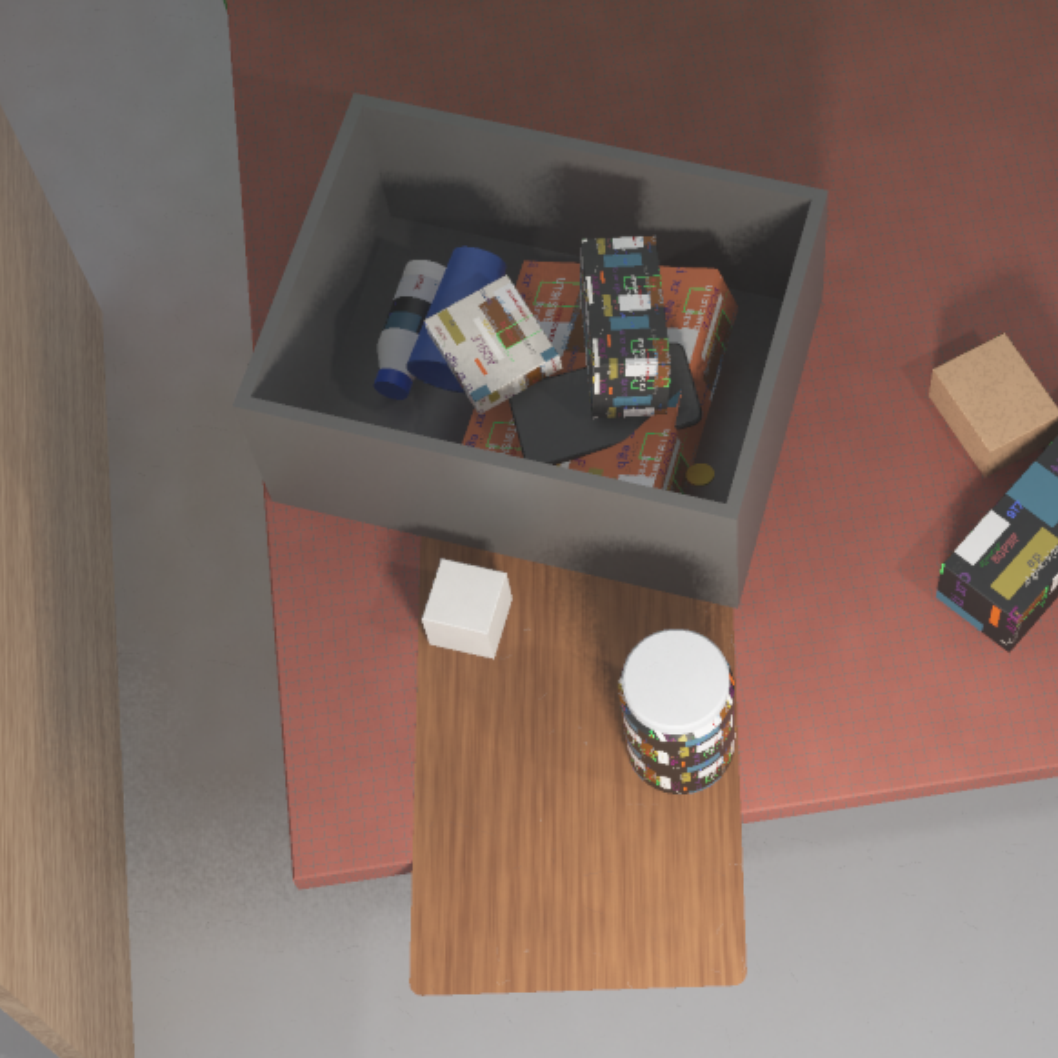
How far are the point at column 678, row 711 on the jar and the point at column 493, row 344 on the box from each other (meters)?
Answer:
0.35 m.
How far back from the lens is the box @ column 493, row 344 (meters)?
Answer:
1.87 m.
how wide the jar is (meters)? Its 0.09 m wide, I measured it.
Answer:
0.09 m.
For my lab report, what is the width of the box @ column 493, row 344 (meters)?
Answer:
0.09 m.
